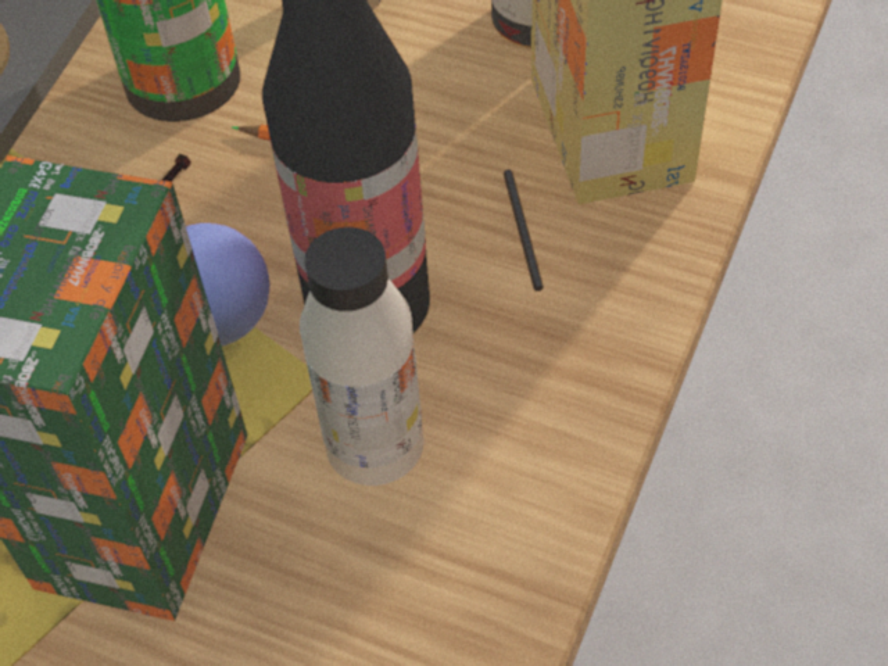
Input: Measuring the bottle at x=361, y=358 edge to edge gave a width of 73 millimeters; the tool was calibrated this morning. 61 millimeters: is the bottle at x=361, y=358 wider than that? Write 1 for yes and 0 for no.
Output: 1
